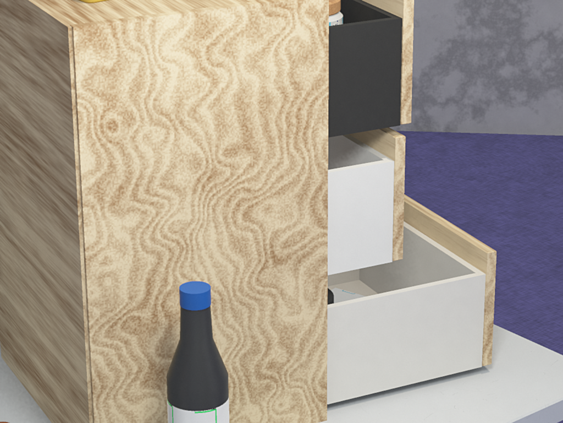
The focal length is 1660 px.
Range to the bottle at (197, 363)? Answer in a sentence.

Measured from the camera, the bottle at (197, 363) is 1.58 meters away.

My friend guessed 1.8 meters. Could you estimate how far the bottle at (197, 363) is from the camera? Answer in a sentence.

Seen from the camera, the bottle at (197, 363) lies at a depth of 1.58 meters.

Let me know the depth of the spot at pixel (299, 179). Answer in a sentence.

The camera depth at the spot at pixel (299, 179) is 1.69 meters.

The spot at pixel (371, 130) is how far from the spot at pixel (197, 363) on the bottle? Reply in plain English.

Straight-line distance, the spot at pixel (197, 363) on the bottle to the spot at pixel (371, 130): 0.33 meters.

